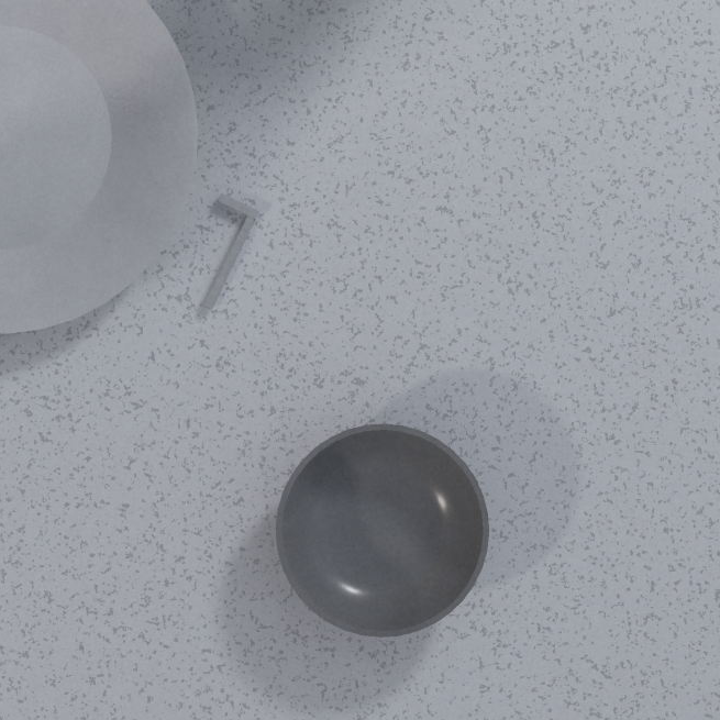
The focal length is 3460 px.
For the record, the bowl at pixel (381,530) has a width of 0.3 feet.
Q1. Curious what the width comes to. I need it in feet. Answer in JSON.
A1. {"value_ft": 0.3}

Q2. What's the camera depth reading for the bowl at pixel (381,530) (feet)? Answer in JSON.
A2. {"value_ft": 5}

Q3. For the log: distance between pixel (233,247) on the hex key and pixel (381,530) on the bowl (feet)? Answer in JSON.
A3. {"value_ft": 0.5}

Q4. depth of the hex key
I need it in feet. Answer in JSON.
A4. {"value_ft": 5}

